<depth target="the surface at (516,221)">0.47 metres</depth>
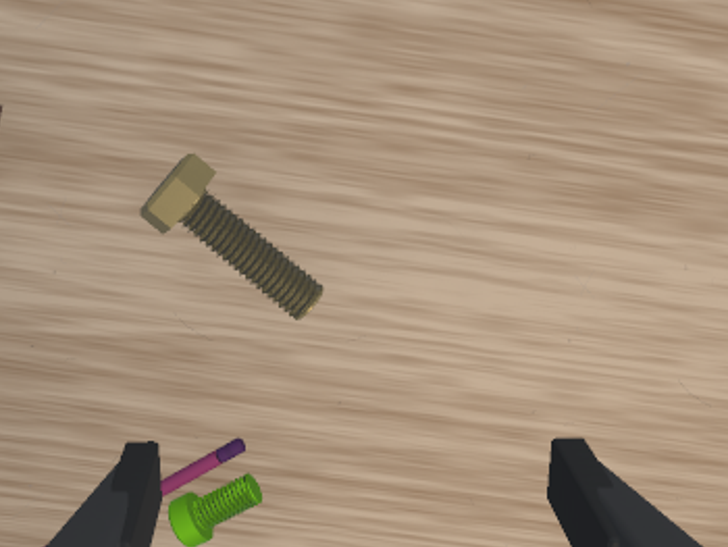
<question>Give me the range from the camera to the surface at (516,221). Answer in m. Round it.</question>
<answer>0.47 metres.</answer>
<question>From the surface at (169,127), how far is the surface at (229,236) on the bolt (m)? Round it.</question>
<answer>Approx. 0.06 metres.</answer>
